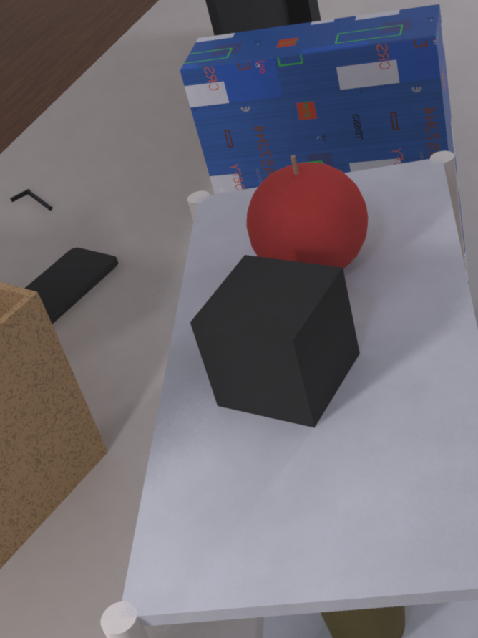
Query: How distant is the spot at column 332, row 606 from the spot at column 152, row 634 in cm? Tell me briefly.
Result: Around 33 centimetres, point to point.
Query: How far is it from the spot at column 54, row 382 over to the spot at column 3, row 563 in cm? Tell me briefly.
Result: The distance is about 14 centimetres.
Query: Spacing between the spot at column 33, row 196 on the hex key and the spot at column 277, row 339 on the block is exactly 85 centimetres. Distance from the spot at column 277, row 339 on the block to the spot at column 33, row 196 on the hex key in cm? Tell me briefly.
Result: I get 85 centimetres.
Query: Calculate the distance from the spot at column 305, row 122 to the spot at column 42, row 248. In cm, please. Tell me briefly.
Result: It comes to 48 centimetres.
